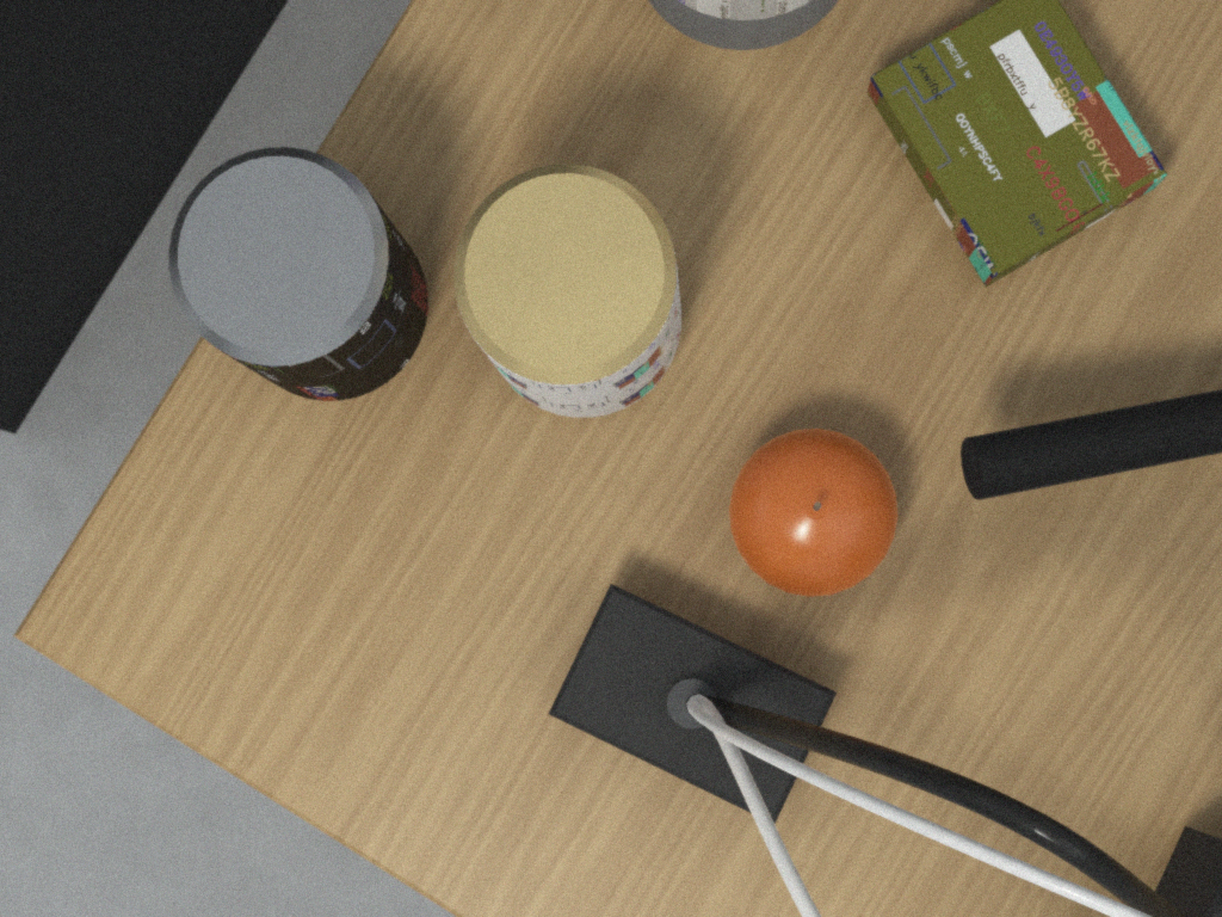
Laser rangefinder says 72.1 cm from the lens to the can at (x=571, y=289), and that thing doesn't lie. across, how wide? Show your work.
Depth = 72.1 cm (as stated)
Endpoints: (457, 302), (677, 280)
Apparent size = sqrt((677 - 457)^2 + (302 - 280)^2) = 221 px
Focal length: about 2180 px
Actual size = depth * apparent size / focal length = 72.1 * 221 / 2180 = 7.3 cm
